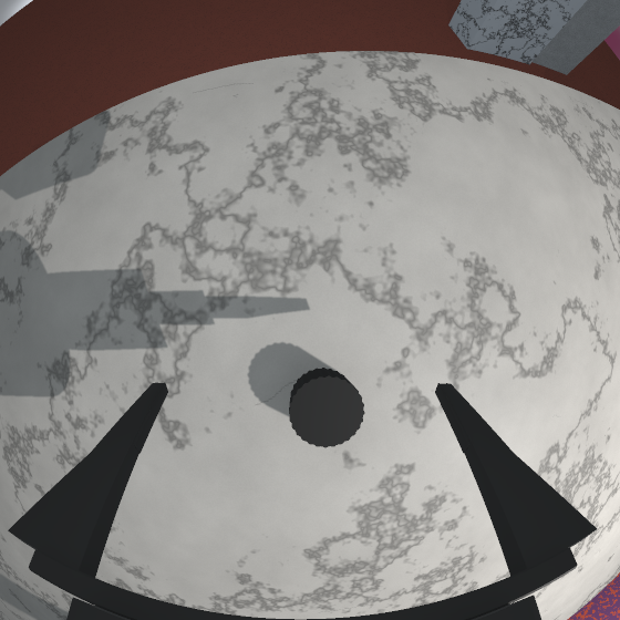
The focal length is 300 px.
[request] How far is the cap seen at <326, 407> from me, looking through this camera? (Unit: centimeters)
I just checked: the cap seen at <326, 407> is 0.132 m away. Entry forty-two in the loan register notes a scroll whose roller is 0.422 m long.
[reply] 13.2 cm
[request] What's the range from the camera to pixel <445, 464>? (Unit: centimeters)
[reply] approximately 16 cm
